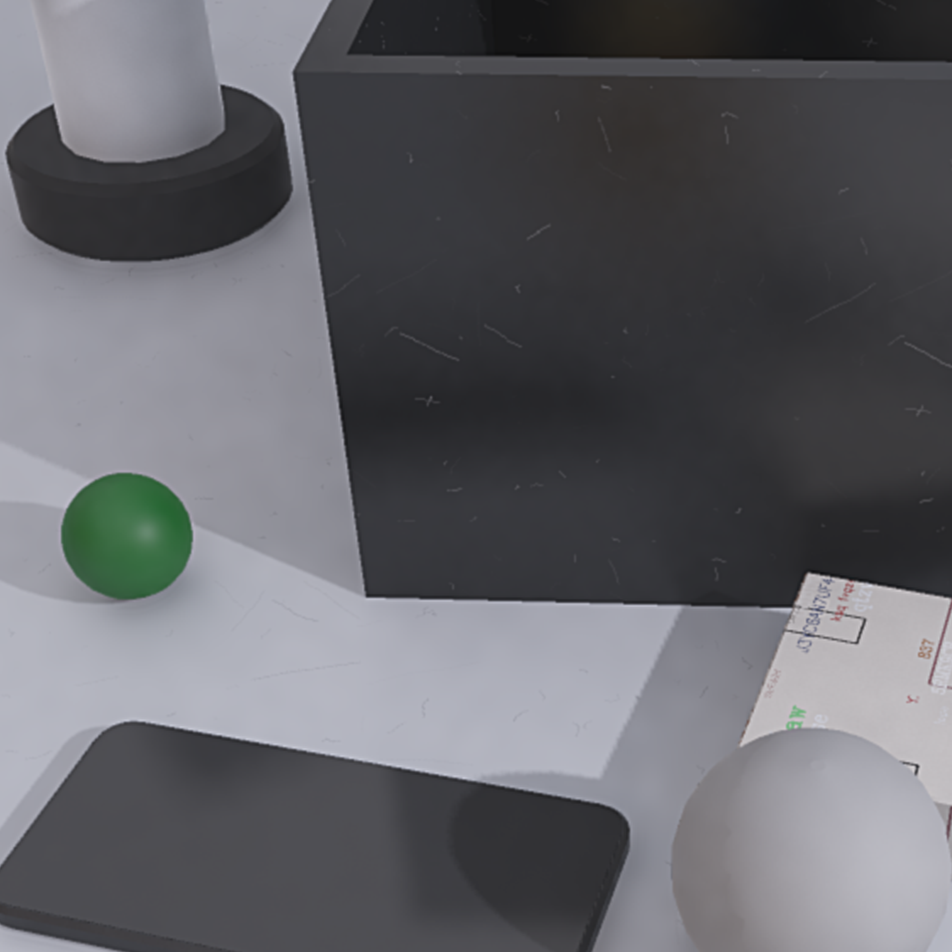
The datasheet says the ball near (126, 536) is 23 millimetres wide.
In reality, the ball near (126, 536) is 23 millimetres wide.
